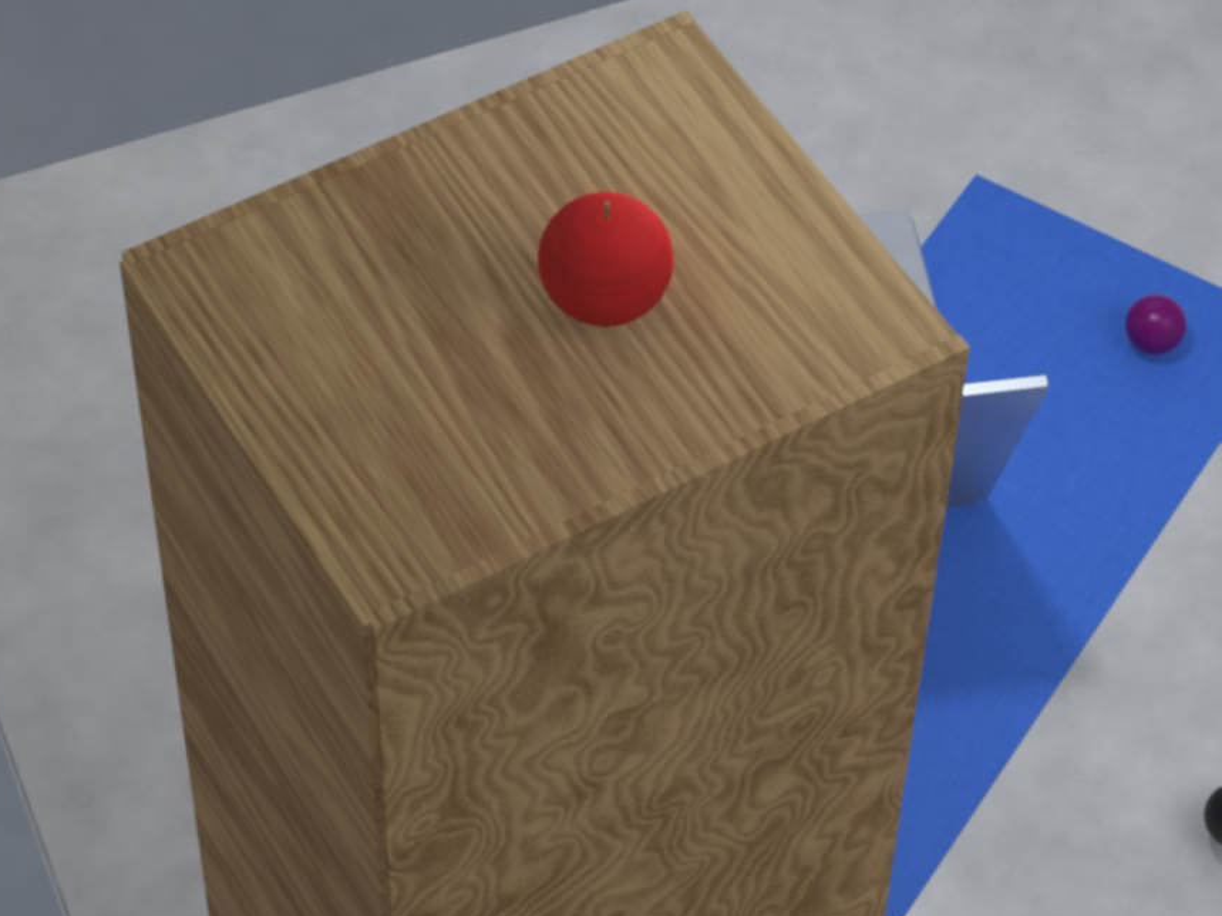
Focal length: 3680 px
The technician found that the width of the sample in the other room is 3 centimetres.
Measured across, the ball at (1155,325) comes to 4 centimetres.
